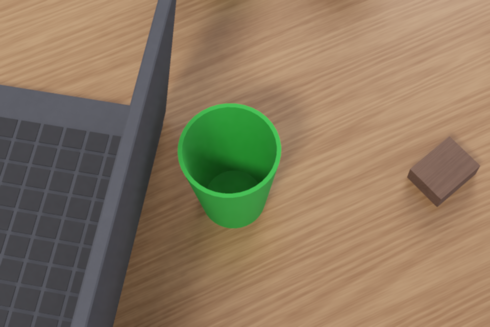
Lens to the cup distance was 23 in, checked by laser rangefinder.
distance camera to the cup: 23 in
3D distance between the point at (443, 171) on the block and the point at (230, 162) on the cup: 5.5 in
